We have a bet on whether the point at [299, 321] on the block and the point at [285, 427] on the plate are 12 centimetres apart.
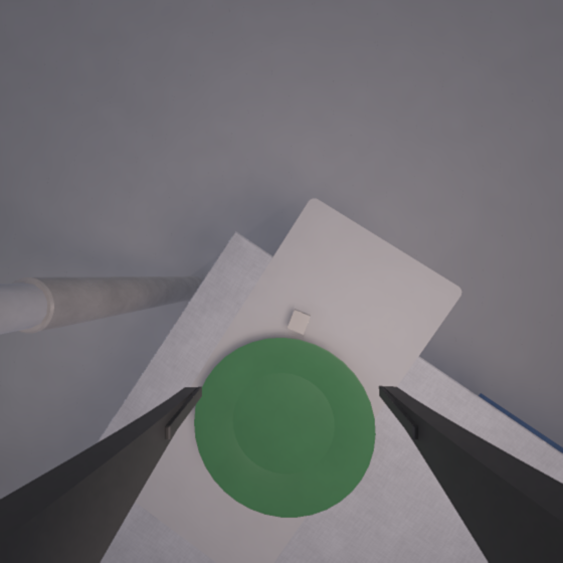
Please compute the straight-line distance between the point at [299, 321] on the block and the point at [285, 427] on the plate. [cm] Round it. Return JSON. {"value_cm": 17}
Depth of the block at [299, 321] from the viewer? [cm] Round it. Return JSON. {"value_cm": 39}
